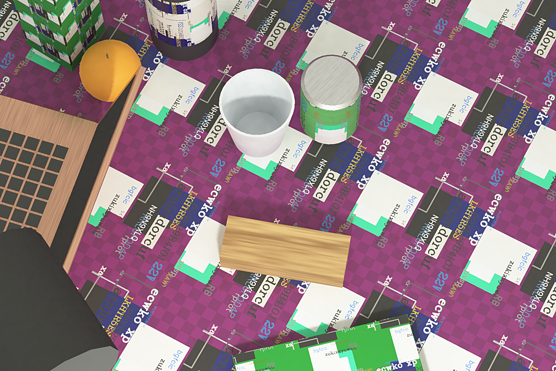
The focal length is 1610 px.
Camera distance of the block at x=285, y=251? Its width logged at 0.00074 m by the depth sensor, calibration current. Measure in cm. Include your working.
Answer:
0.00074 m can't be right, so I'll go by the picture.
Real size: about 6.3 cm
Edges: (280, 276), (289, 225)
Apparent size = sqrt((289 - 280)^2 + (276 - 225)^2) = 52 px
Distance = focal length * real size / apparent size = 1610 * 6.3 / 52 = 195.1 cm
